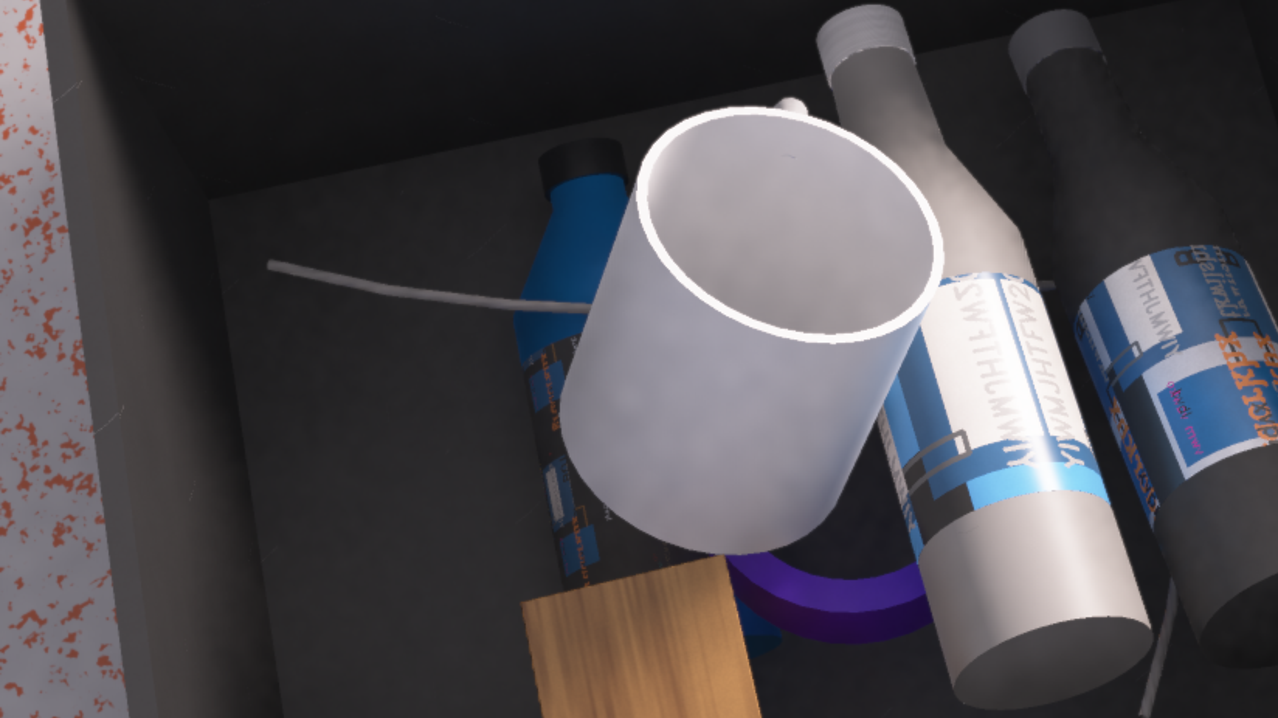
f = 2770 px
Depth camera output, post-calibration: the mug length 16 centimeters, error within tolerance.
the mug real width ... 10.8 centimeters
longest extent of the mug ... 16 centimeters
